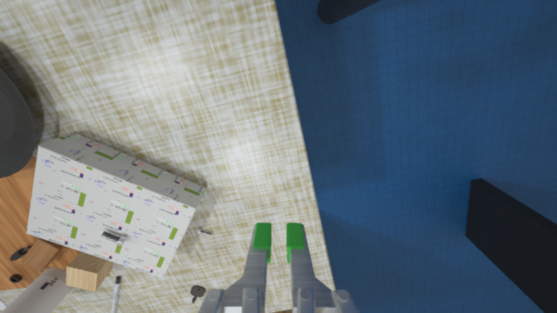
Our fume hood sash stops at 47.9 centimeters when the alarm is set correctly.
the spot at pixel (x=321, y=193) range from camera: 108.2 centimeters.
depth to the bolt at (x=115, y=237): 29 centimeters.
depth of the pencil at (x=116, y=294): 40.1 centimeters.
